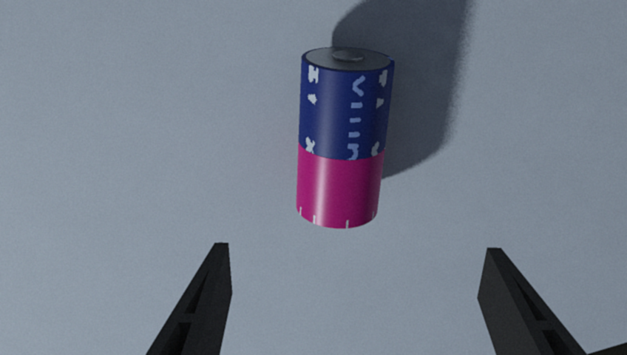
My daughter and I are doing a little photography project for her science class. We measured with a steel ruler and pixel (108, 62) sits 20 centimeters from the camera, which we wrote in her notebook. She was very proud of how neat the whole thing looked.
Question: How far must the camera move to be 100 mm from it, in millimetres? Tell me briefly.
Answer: That would be 100 mm.

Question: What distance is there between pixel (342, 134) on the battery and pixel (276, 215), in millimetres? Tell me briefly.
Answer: Straight line: 65 mm.

